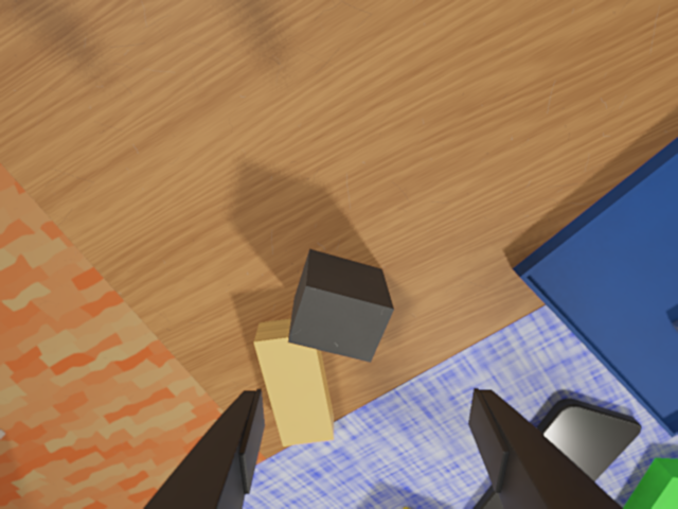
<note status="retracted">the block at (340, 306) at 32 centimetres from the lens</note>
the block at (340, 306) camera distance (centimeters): 19
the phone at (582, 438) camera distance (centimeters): 28
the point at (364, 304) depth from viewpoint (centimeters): 19
